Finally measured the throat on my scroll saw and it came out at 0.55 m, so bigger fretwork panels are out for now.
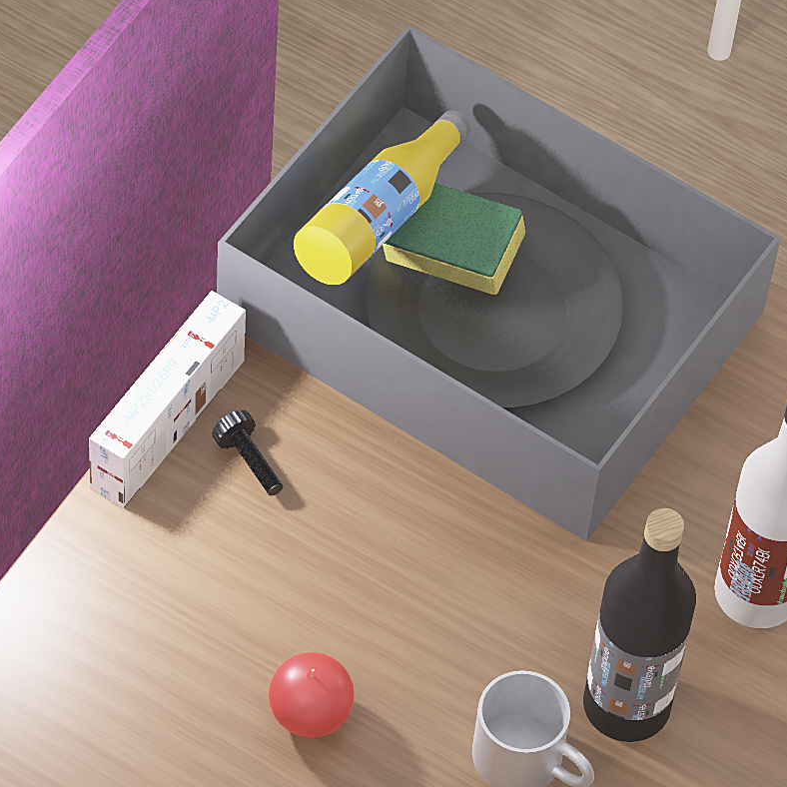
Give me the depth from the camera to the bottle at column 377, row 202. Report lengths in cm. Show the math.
Physical size ~ 5.8 cm
Edges: (362, 170), (408, 217)
Size in the image = sqrt((408 - 362)**2 + (217 - 170)**2) = 66 px
Focal length ~ 4000 px
Depth = focal length * physical size / size in the image = 4000 * 5.8 / 66 = 351.5 cm
